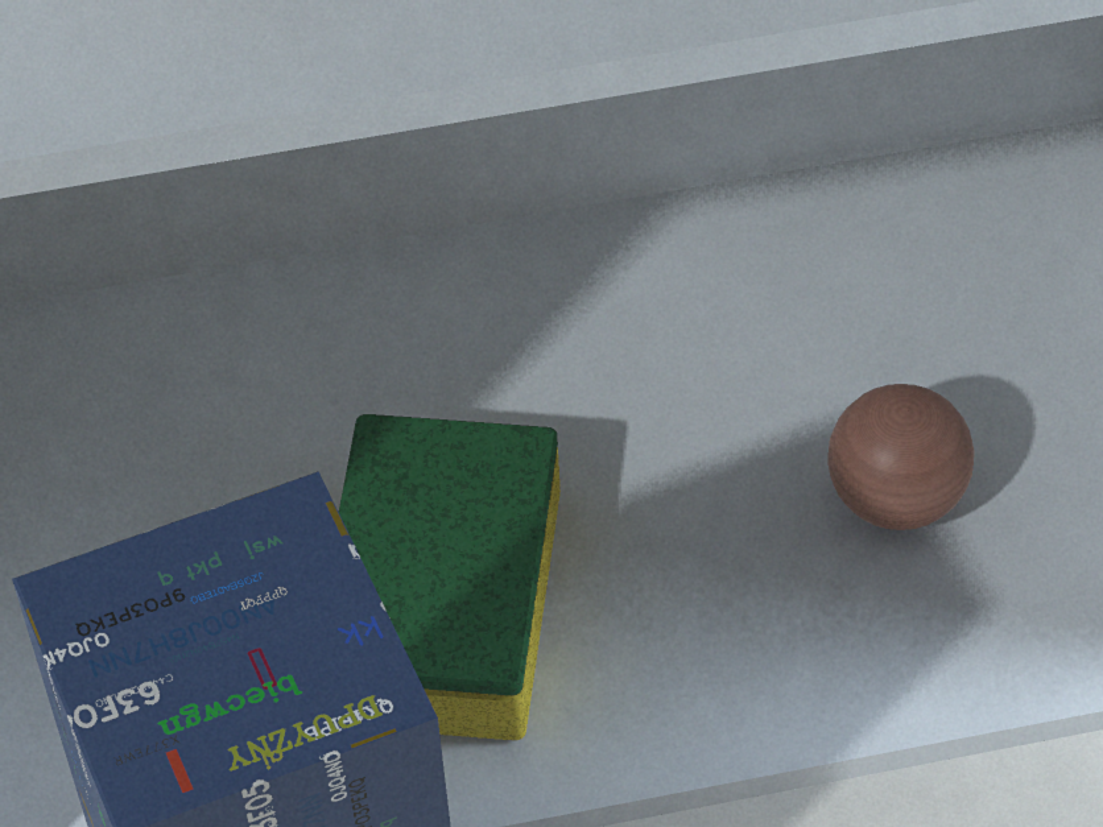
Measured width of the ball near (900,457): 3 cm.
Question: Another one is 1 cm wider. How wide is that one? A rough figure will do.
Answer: 4 cm

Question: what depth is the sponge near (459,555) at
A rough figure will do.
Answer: roughly 65 cm

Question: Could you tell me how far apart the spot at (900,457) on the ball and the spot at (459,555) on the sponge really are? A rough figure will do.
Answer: roughly 9 cm

